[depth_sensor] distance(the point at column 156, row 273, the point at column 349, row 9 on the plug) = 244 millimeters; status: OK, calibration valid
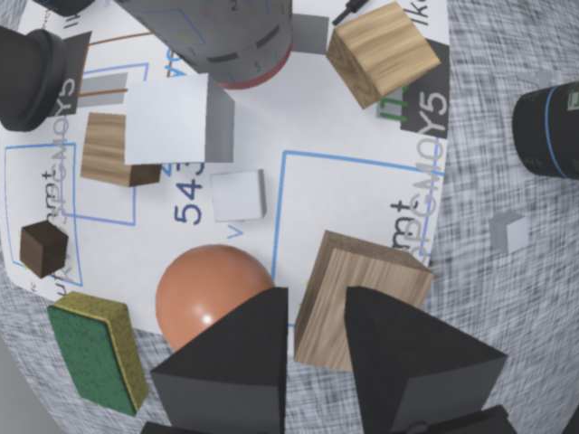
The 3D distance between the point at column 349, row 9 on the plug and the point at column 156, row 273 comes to 244 millimeters.
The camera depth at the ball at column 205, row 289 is 128 millimeters.
